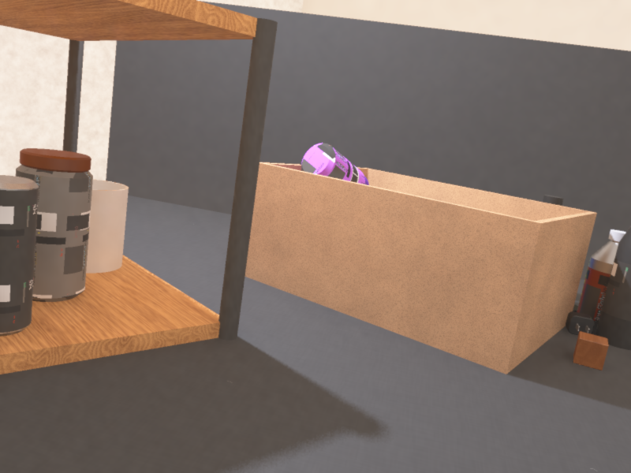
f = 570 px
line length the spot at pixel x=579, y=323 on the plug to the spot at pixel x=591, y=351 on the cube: 12.9 centimetres
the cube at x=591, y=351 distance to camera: 68 centimetres
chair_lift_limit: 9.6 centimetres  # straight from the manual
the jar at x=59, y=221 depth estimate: 56.6 centimetres
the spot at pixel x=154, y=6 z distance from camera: 47.4 centimetres
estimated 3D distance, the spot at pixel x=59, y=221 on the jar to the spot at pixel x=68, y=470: 28.1 centimetres
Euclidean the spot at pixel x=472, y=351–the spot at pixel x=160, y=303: 35.4 centimetres
